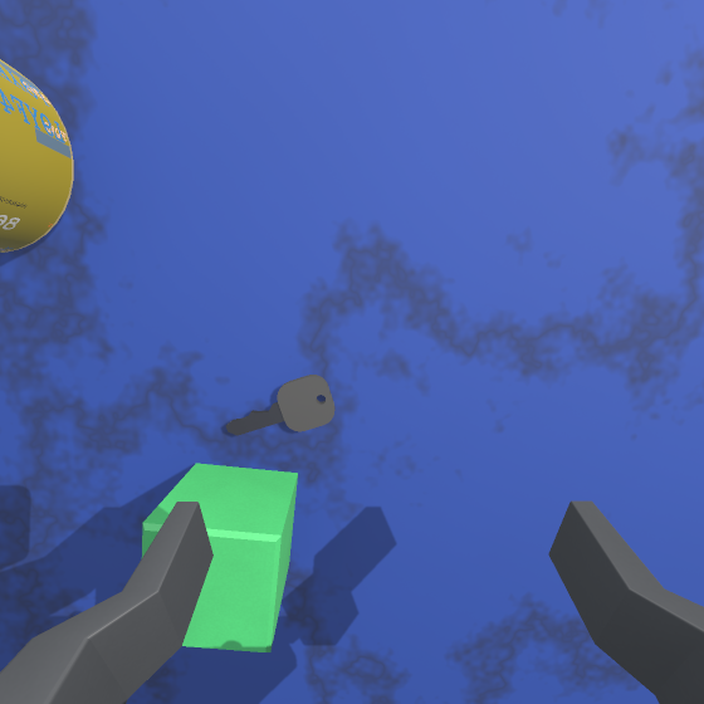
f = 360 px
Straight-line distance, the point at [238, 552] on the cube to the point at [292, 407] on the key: 0.053 m.
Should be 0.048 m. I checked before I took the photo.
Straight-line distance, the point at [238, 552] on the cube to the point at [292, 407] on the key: 0.048 m.
